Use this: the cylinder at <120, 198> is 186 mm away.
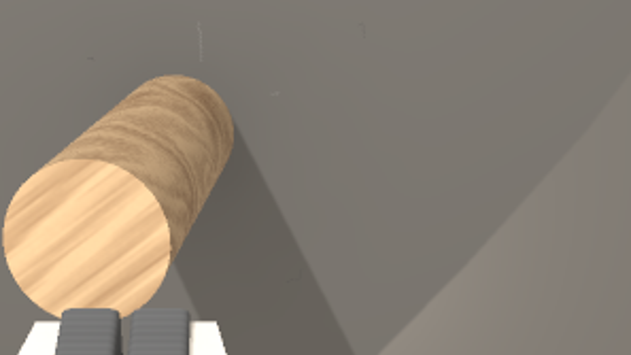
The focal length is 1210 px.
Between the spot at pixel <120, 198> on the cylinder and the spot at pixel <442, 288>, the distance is 112 mm.
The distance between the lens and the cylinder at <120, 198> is 186 mm.
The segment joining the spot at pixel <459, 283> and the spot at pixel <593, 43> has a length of 61 mm.
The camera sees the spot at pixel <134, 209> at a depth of 186 mm.
